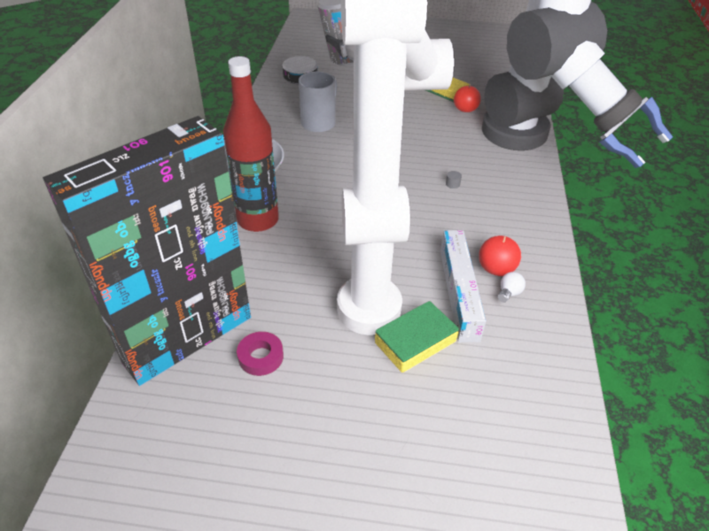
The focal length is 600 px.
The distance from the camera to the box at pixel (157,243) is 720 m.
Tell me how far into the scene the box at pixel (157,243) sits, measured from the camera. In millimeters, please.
About 720 millimetres, going by the photo. Is 720 m a typo?
